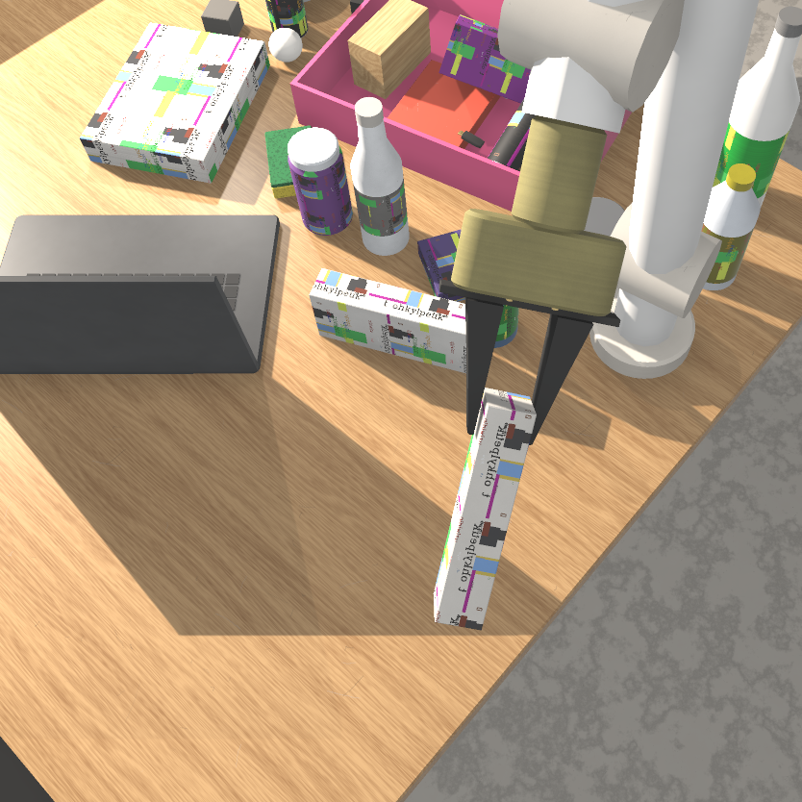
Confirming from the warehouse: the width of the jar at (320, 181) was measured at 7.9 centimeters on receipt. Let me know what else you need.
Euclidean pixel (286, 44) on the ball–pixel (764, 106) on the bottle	84.9 centimeters.
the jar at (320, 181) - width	7.9 centimeters.
